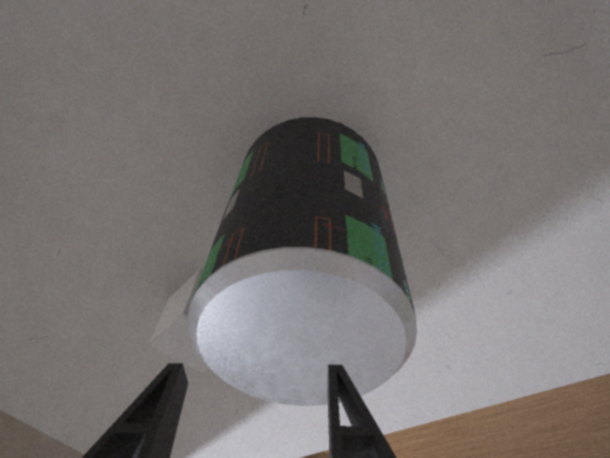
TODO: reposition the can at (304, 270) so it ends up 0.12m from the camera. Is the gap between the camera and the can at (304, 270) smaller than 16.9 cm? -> yes
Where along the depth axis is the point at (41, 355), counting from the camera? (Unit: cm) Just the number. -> 31.8
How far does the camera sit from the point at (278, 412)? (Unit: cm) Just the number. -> 35.2
